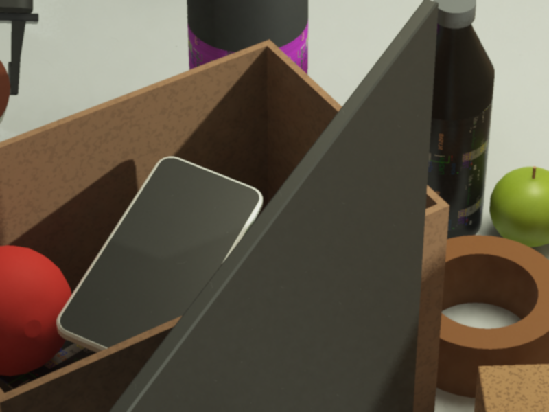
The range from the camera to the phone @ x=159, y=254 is 1.264 meters.
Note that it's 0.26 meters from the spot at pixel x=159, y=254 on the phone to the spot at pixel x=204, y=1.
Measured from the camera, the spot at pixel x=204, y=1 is 1.544 meters away.
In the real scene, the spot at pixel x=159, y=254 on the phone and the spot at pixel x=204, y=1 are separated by 0.26 meters, point to point.
